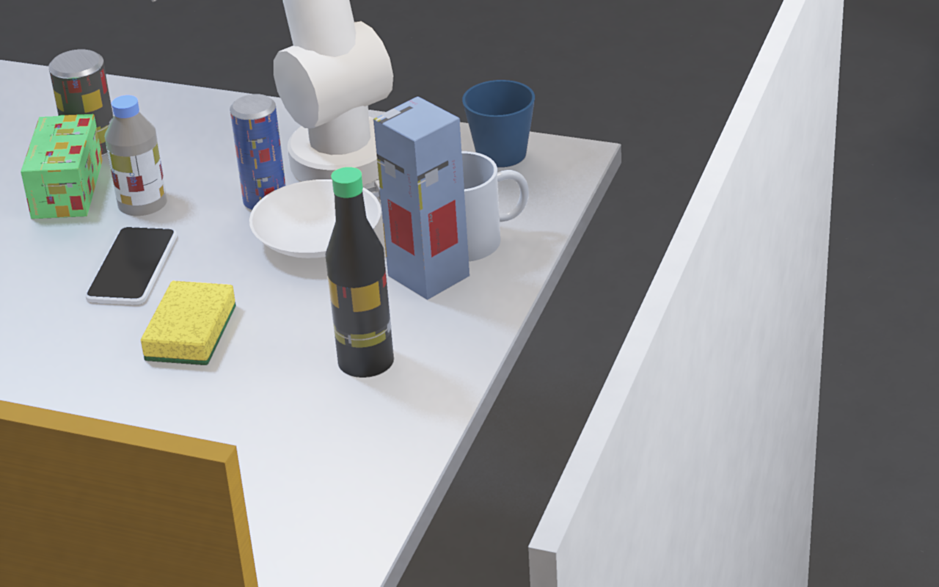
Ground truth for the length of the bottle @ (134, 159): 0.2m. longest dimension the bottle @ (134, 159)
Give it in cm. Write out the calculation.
Actual span = 20.0 cm (given)
There's nothing to calculate: the length is 20.0 cm.
